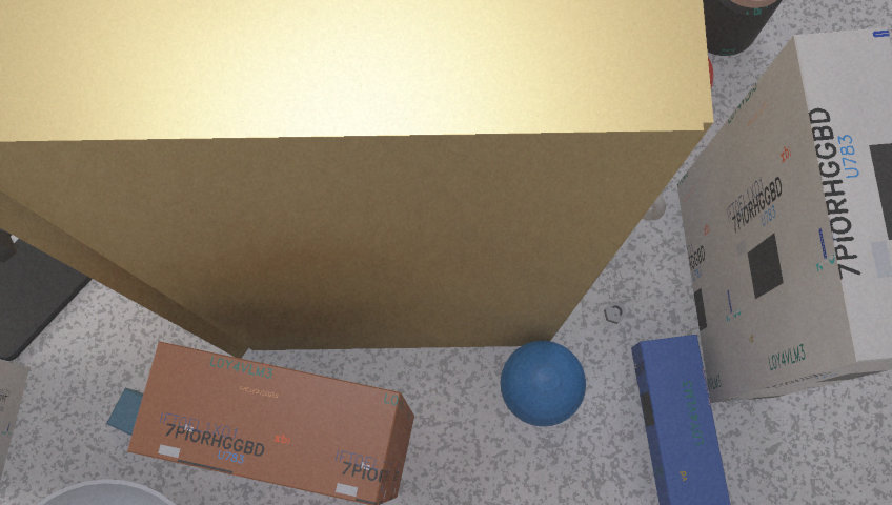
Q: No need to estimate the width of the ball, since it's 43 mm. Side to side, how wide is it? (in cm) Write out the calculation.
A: Actual size ≈ 4.3 cm (given)
Answer: 4.3 cm
